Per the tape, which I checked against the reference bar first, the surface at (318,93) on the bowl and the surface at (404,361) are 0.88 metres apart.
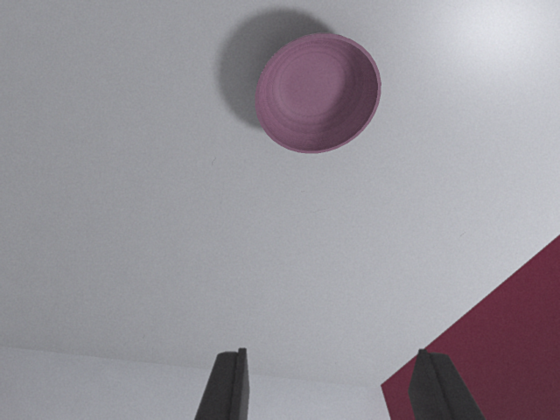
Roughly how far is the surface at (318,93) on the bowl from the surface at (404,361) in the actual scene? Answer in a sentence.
It comes to 0.88 metres.
